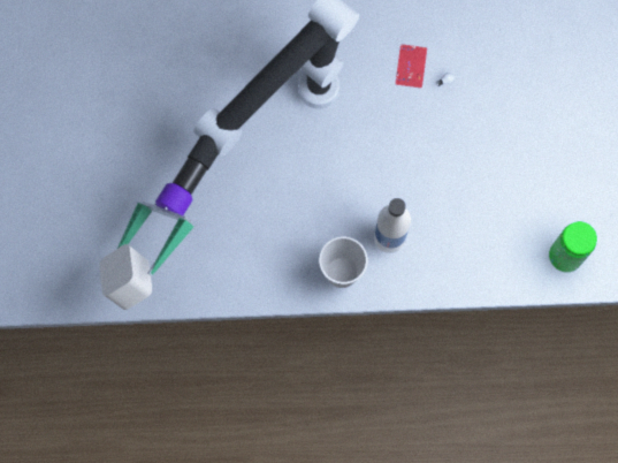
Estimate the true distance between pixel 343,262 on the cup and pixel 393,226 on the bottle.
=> 0.18 m
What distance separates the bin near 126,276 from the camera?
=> 2.45 m
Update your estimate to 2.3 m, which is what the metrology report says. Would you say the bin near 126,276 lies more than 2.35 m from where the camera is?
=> No
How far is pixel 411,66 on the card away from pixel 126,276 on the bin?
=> 0.67 m
